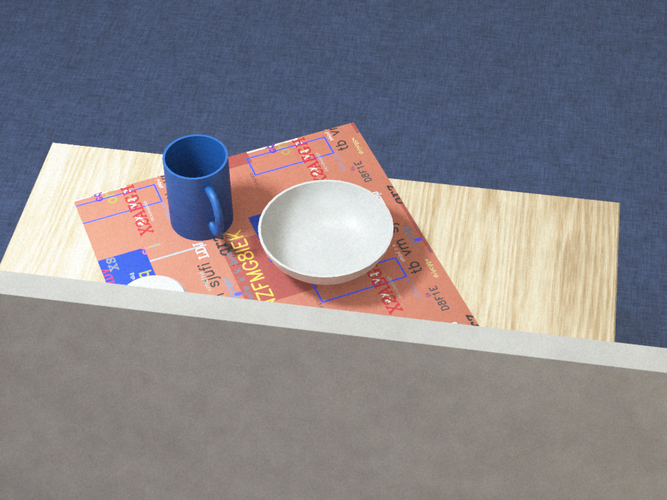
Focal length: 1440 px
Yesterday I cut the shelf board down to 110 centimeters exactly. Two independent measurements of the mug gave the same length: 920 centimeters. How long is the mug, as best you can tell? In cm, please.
I think there's been a mix-up: it looks like 13 centimeters, not 920 centimeters.
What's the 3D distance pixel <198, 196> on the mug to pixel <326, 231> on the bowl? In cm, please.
approximately 17 centimeters
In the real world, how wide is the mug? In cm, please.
approximately 8 centimeters
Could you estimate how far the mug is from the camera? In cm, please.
approximately 174 centimeters
